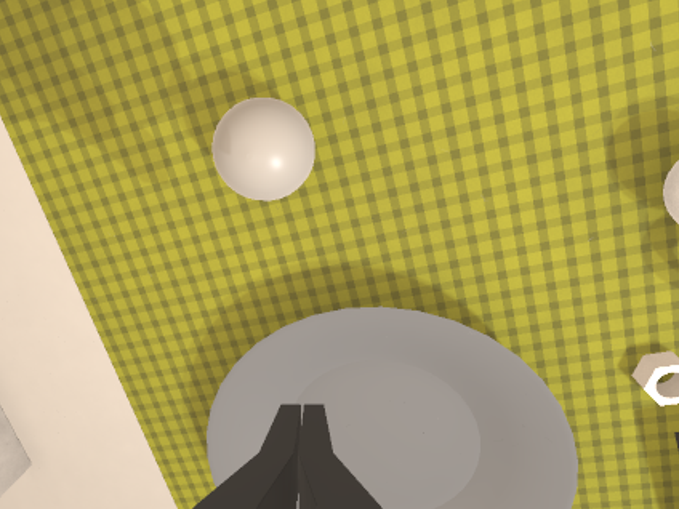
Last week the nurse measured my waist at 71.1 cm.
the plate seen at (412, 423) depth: 22.6 cm.
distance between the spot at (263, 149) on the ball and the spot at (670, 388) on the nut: 20.4 cm.
